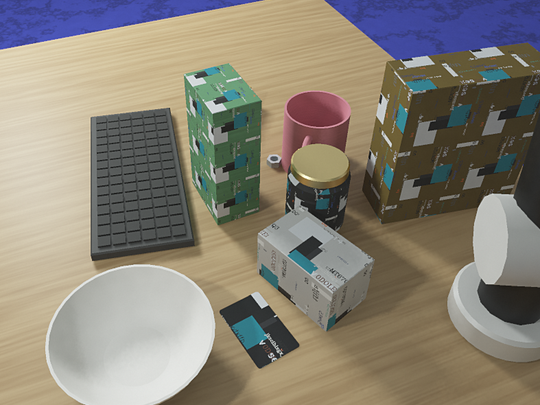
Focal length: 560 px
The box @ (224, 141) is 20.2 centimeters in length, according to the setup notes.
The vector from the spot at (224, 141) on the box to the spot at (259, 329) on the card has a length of 21.8 centimeters.
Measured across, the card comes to 5.2 centimeters.
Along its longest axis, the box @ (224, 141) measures 20.2 centimeters.
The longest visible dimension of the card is 8.3 centimeters.
